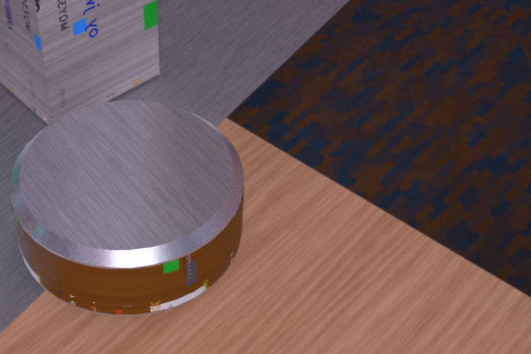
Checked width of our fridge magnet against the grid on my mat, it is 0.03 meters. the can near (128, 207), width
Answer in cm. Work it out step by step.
Distance from the camera ≈ 34.3 cm
Opposite edges: (12, 208), (242, 208)
Size in pixels = 242 − 12 = 230 px
Focal length ≈ 970 px
Real size = distance from the camera × size in pixels / focal length = 34.3 × 230 / 970 = 8.1 cm
